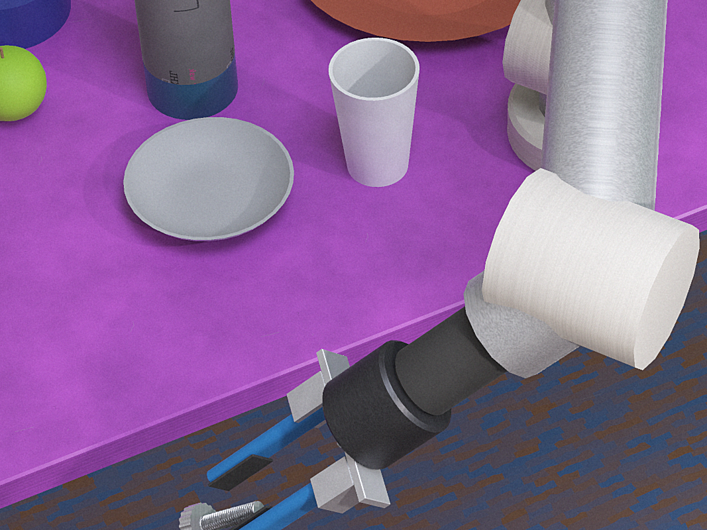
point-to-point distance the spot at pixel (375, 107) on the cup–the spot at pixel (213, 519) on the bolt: 0.41 meters
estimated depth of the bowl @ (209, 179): 1.91 meters
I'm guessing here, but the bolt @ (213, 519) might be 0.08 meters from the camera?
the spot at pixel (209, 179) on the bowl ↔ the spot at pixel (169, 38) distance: 0.12 meters
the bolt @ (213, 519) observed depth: 1.54 meters
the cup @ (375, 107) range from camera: 1.82 meters
